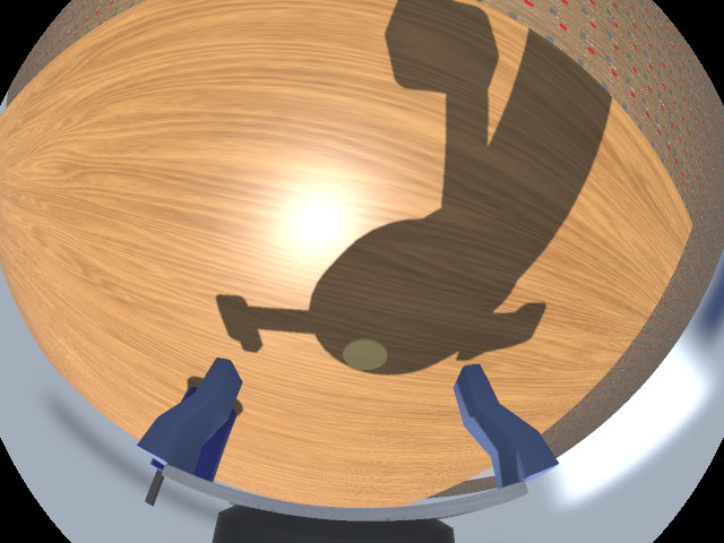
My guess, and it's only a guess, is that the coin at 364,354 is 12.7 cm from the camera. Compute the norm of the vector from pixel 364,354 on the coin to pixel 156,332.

14.3 cm

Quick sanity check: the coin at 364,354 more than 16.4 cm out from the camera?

no

